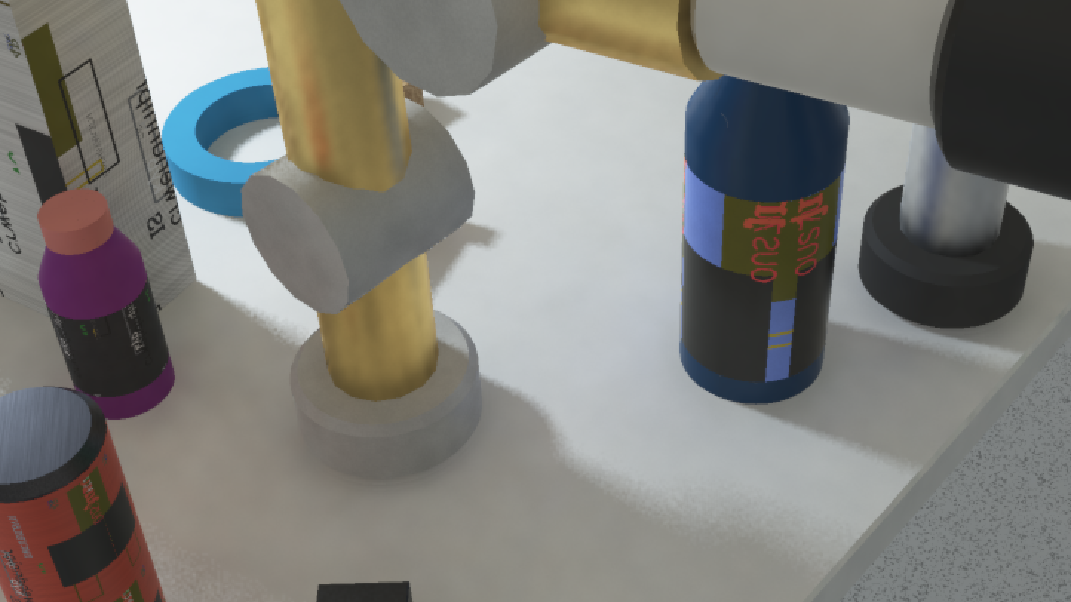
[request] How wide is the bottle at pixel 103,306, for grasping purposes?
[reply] 45 mm, roughly.
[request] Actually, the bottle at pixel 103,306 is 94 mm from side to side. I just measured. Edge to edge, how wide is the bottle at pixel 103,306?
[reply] 94 mm wide.
